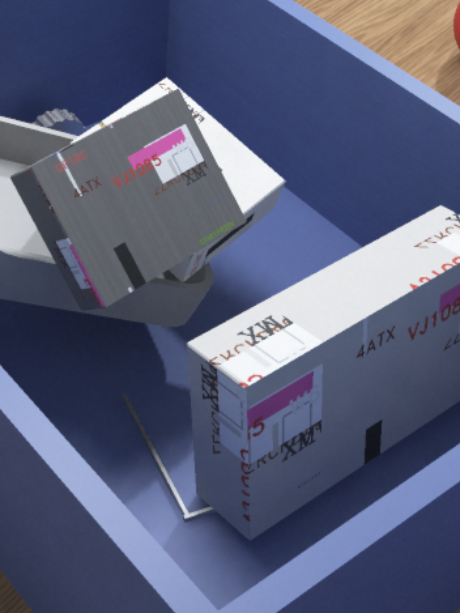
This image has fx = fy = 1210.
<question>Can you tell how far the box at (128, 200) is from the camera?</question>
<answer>21.3 inches</answer>
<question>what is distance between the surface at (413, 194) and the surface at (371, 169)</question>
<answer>1.2 inches</answer>
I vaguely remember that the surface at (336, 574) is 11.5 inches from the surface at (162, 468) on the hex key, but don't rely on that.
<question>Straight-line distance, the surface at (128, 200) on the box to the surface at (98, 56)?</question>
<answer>9.6 inches</answer>
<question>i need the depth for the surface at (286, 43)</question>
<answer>27.3 inches</answer>
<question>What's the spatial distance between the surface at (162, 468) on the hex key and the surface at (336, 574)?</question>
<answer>7 inches</answer>
